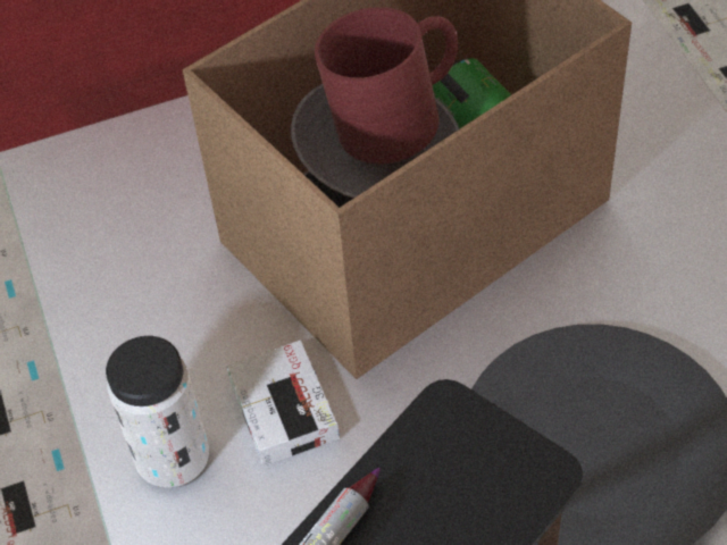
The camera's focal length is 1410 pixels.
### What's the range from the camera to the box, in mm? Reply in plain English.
About 1158 mm from the camera.

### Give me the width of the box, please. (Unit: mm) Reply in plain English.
Probably around 67 mm.

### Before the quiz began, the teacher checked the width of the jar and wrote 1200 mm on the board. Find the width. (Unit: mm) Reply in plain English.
I think there's been a mix-up: it looks like 59 mm, not 1200 mm.

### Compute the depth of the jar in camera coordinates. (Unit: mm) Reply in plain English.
The jar sits about 1051 mm away.

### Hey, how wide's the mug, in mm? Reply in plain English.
Somewhere near 96 mm.

